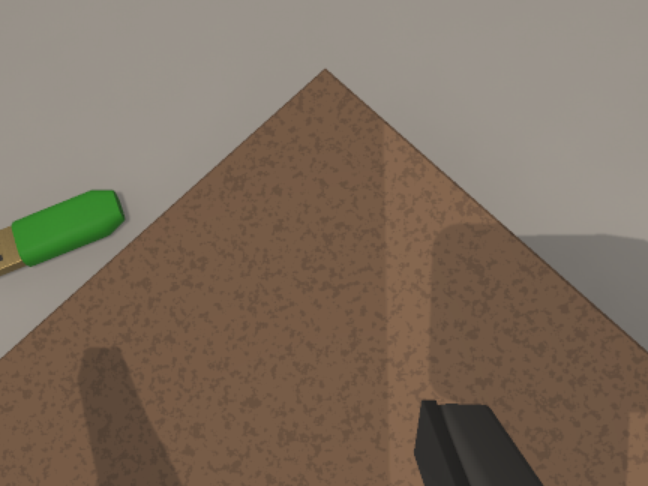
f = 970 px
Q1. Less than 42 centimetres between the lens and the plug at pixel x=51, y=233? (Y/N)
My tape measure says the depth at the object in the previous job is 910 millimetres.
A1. Y

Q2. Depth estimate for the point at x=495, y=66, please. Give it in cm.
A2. approximately 28.2 centimetres

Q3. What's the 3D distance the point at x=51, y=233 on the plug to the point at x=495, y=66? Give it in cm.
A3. approximately 13.5 centimetres

